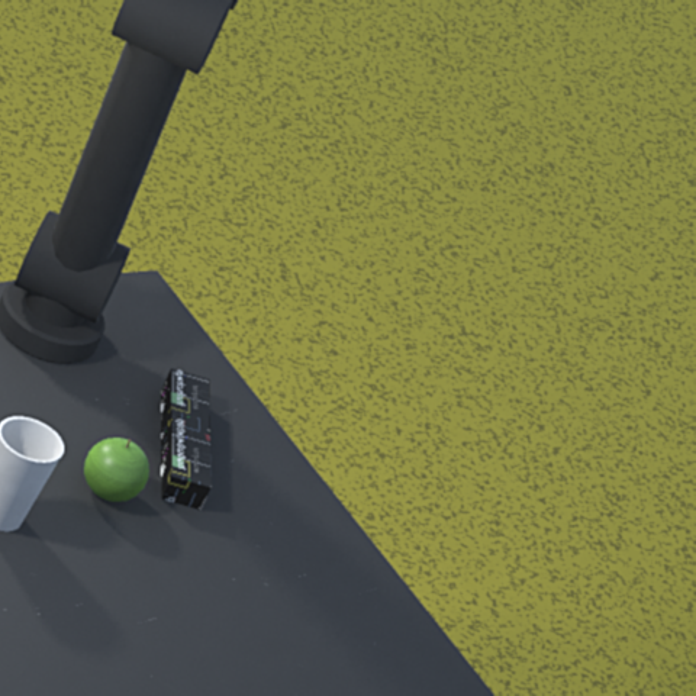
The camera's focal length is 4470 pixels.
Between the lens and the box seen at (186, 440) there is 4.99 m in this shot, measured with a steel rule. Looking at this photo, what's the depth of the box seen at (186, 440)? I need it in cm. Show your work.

Depth ≈ 499.0 cm (from the question)
So the depth is 499.0 cm.
